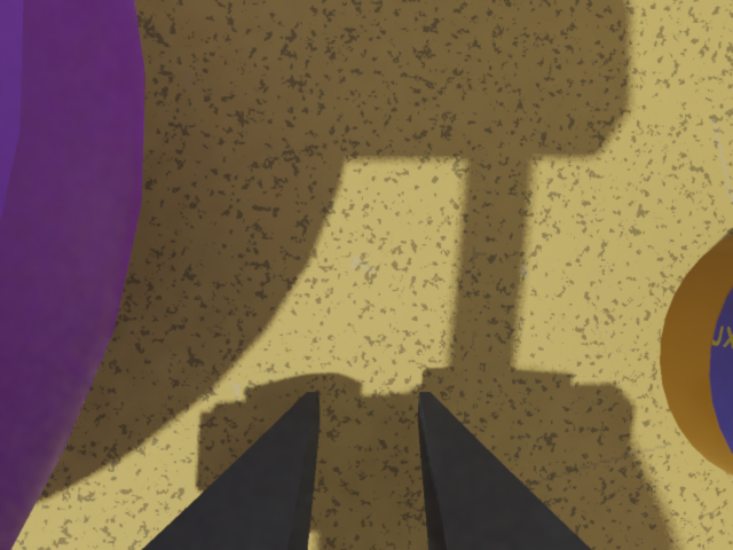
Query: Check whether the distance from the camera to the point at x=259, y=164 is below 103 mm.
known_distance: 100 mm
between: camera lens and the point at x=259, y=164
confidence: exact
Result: Yes.
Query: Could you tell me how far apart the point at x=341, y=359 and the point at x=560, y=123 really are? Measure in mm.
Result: 73 mm.
